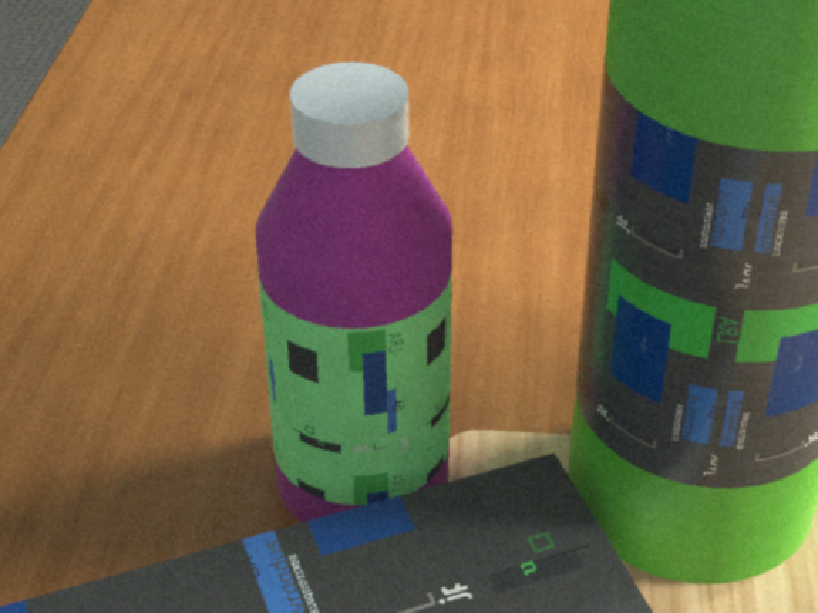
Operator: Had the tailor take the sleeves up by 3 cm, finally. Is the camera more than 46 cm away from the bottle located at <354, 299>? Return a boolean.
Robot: False
